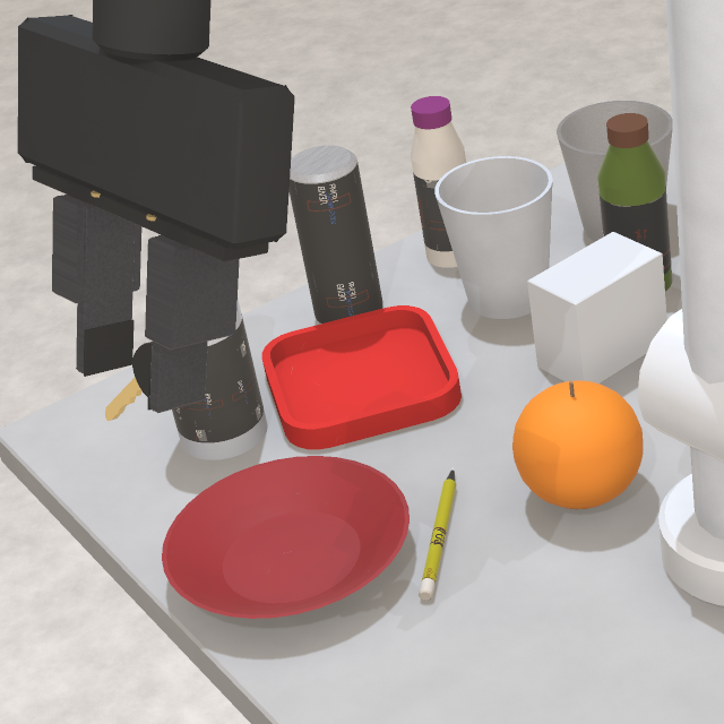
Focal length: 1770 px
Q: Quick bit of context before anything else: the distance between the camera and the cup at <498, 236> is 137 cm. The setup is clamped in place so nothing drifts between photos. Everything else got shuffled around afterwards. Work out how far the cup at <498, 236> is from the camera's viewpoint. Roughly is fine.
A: The distance from the camera to the cup at <498, 236> is 137 cm.
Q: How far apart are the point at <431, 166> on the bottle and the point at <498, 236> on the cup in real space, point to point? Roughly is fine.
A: Going straight from the point at <431, 166> on the bottle to the point at <498, 236> on the cup covers 11 cm.
